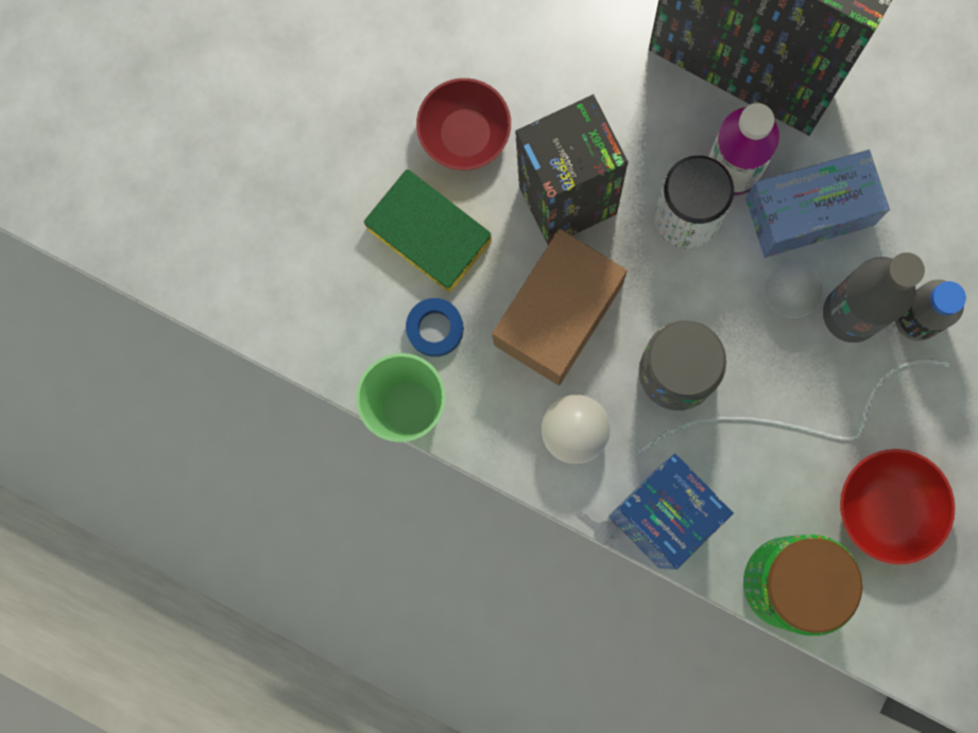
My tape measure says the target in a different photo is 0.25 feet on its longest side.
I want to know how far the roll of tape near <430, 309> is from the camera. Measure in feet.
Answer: 4.9
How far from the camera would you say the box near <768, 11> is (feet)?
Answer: 4.3
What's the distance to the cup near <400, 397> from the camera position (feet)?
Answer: 4.9
